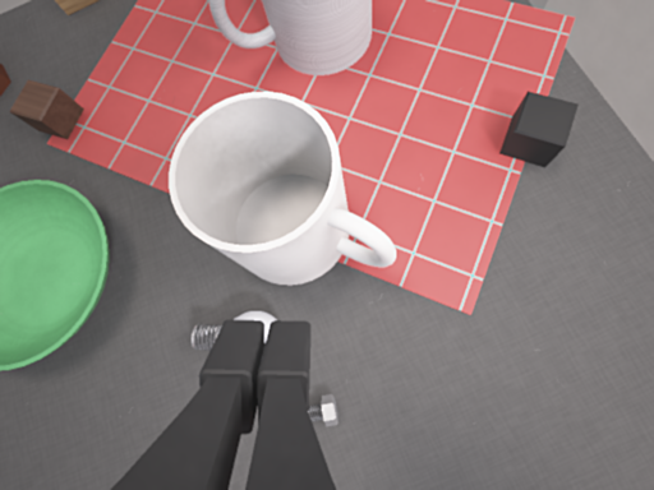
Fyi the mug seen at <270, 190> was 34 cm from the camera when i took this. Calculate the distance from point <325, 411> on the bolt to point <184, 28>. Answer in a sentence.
The distance from point <325, 411> on the bolt to point <184, 28> is 39.3 cm.
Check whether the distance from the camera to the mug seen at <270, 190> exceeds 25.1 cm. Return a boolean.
True
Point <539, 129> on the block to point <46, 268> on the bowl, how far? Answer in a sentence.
Point <539, 129> on the block and point <46, 268> on the bowl are 42.6 cm apart.
